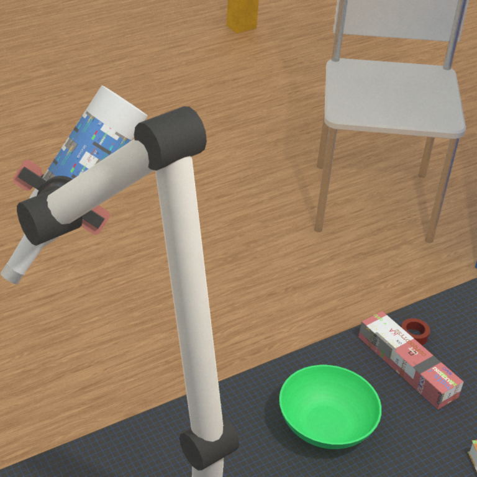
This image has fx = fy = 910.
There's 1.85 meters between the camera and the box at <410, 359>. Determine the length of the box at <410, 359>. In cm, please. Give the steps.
Distance = 185.0 cm (from the question)
Edges: (366, 318), (454, 399)
Apparent size = √((454 - 366)² + (399 - 318)²) = 120 px
Physical size = distance × apparent size / focal length = 185.0 × 120 / 910 = 24.4 cm
